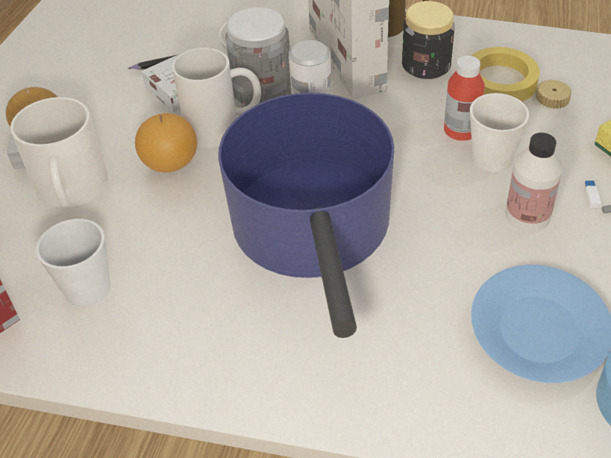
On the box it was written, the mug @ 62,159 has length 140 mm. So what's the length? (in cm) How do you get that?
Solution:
Real size = 14.0 cm (given)
Answer: 14.0 cm
